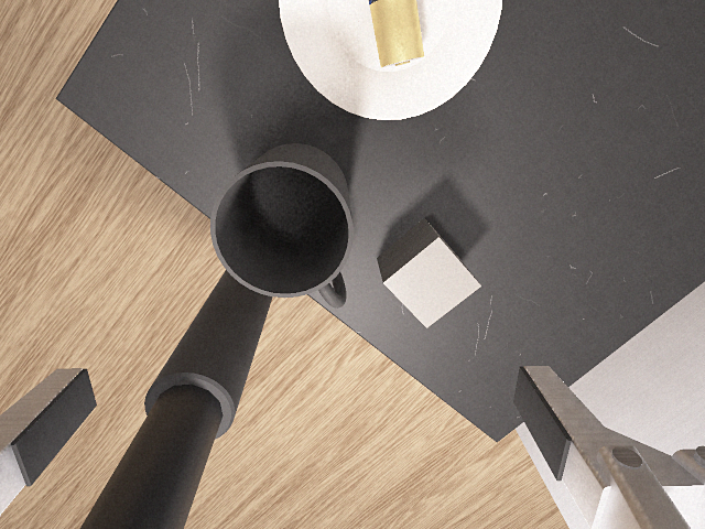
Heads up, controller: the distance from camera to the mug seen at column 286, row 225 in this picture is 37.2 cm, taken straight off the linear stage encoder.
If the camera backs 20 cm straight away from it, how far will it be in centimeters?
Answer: 57.2 cm
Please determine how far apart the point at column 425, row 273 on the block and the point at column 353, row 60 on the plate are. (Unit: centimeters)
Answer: 17.6 cm
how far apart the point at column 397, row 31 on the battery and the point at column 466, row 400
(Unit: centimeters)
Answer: 36.3 cm
